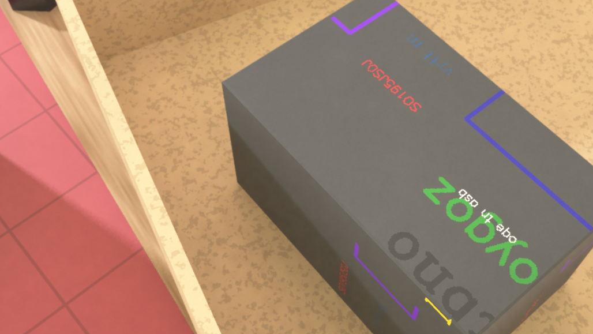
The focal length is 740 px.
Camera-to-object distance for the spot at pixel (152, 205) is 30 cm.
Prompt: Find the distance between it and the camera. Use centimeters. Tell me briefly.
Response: The camera is 30 cm from the spot at pixel (152, 205).

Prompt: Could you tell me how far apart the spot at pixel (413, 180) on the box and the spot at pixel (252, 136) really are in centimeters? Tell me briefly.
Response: 8 cm

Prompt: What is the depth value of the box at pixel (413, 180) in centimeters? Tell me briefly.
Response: It's 30.6 cm away.

